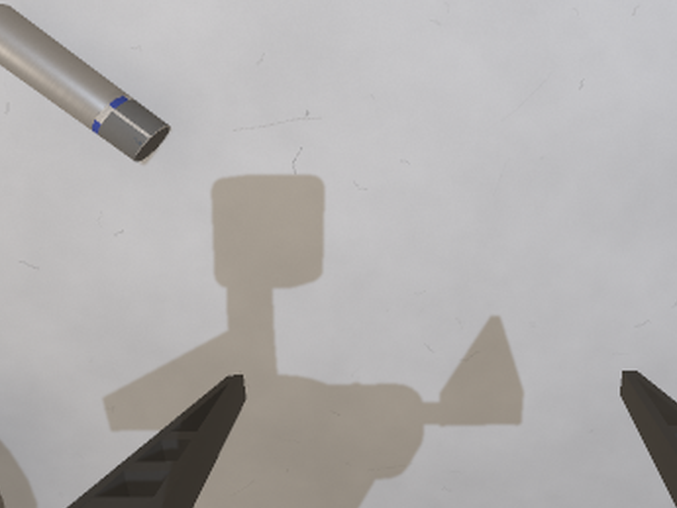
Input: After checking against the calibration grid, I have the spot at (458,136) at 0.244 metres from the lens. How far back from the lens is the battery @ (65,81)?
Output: 0.244 metres.
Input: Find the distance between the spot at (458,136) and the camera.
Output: 0.244 metres.
